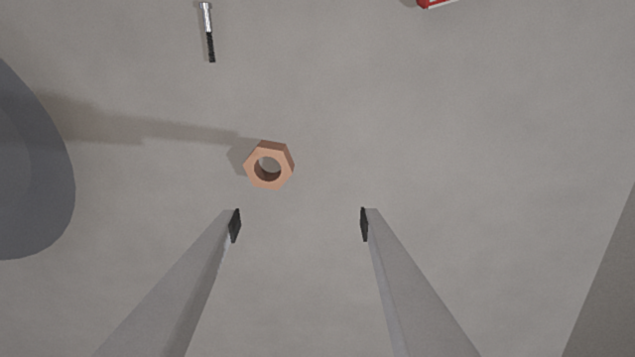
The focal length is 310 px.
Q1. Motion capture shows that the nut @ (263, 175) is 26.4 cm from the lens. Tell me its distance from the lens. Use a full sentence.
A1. The camera sees the nut @ (263, 175) at a depth of 26.4 cm.

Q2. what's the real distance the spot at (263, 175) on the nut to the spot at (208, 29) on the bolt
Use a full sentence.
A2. The vector from the spot at (263, 175) on the nut to the spot at (208, 29) on the bolt has a length of 11.7 cm.

